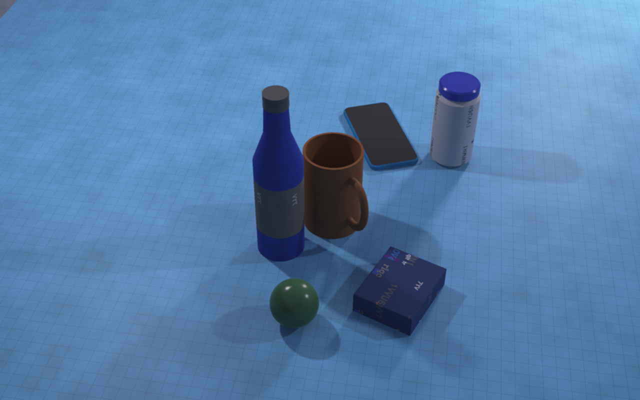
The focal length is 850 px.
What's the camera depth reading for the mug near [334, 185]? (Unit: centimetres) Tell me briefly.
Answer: Maybe 102.9 cm.
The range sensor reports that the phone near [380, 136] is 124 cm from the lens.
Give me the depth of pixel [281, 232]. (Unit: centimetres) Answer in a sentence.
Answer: The camera is 102.4 cm from pixel [281, 232].
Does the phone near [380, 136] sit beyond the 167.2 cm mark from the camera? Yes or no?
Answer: no
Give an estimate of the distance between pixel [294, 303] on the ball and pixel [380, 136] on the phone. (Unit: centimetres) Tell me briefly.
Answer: 38.5 cm
